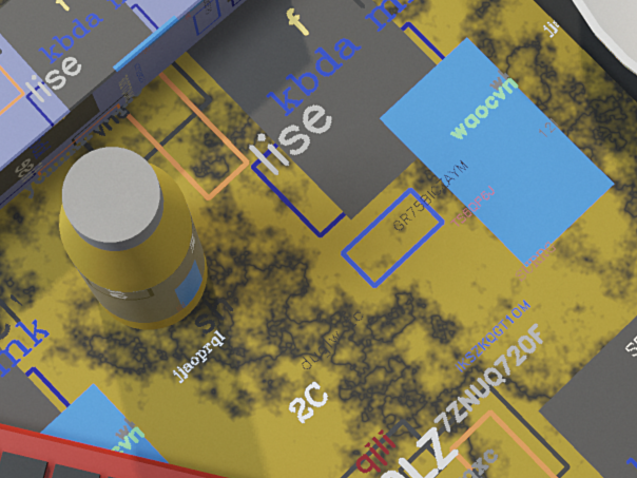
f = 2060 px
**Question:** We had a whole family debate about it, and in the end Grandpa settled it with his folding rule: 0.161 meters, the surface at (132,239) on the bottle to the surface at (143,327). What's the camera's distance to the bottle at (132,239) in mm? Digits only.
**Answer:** 878

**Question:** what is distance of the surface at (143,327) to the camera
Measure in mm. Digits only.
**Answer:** 1032

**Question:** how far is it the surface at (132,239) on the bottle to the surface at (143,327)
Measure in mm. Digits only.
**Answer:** 161

